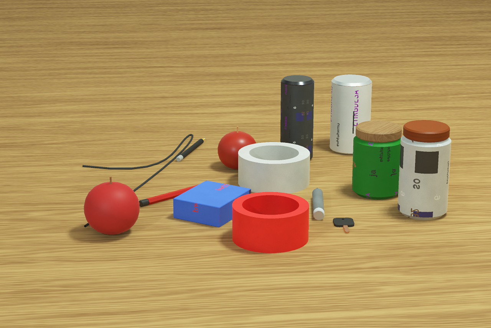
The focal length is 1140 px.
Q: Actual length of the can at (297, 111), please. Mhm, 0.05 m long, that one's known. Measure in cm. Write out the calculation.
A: Real span = 5.0 cm (given)
Answer: 5.0 cm
